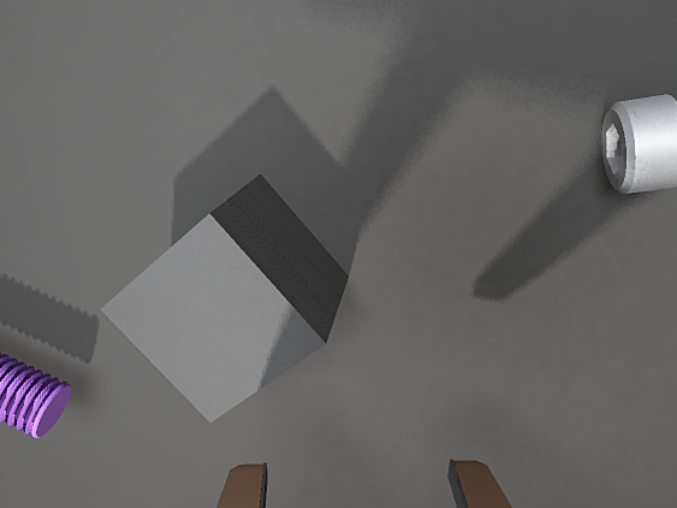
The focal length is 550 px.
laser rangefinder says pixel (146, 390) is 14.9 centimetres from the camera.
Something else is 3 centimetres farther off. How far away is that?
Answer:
It works out to 17.9 centimetres.
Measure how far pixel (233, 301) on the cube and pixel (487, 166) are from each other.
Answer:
It comes to 5.9 centimetres.
